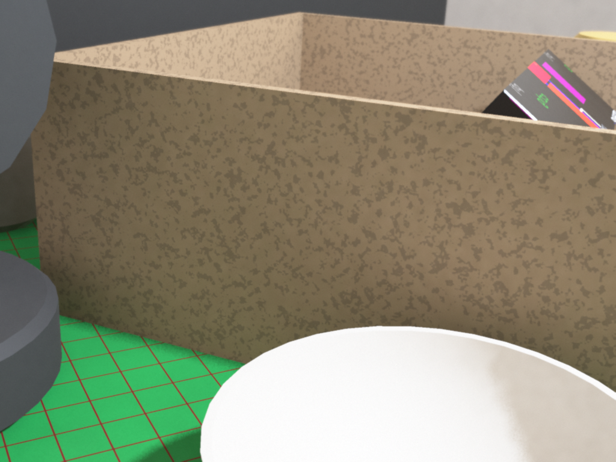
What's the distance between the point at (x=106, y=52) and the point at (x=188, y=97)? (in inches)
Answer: I'd say 3.5 in.
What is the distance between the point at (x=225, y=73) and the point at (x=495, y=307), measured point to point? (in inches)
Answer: Close to 10.6 in.
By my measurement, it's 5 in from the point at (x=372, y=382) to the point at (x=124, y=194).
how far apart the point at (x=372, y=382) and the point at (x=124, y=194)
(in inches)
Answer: 5 in, going by the figure you gave.
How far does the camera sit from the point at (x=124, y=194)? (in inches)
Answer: The depth is 12.5 in.
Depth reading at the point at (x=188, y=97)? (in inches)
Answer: 11.5 in.
